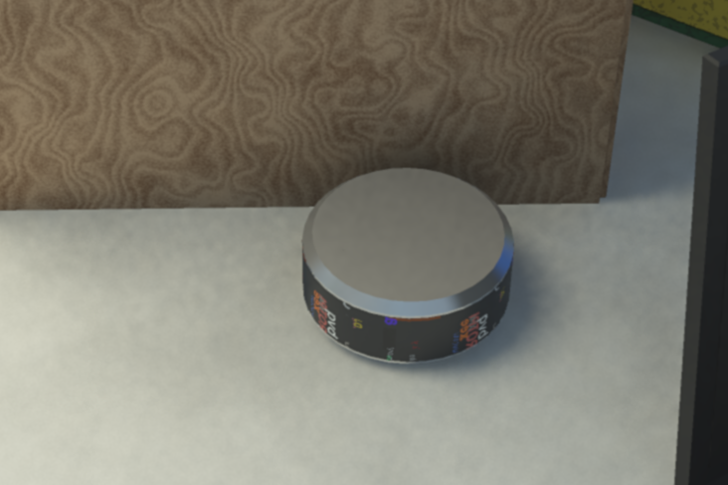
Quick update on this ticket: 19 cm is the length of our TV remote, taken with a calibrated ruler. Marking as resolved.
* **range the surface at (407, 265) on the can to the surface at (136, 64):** 13.6 cm
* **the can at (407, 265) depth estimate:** 76.2 cm
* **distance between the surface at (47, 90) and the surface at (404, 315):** 17.4 cm
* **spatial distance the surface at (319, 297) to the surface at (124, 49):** 12.6 cm
